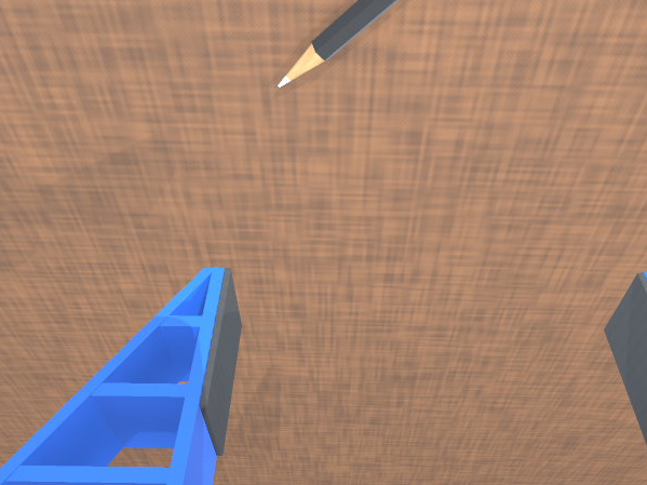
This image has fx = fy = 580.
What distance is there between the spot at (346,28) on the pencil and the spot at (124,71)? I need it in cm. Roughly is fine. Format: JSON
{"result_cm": 9}
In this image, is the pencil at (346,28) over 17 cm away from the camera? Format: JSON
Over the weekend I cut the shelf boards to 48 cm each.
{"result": true}
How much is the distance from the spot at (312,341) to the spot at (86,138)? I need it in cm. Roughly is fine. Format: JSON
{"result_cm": 18}
